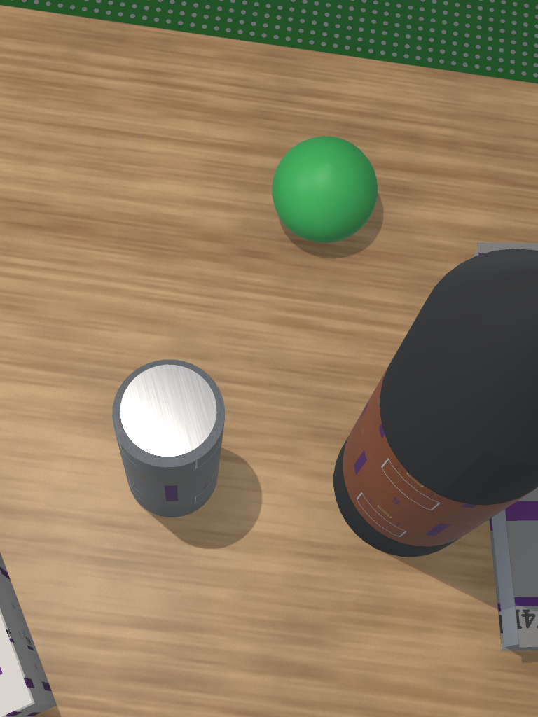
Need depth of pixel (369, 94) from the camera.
695mm
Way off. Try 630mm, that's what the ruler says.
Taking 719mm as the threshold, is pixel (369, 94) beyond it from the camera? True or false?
false
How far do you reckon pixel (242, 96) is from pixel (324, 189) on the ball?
118mm
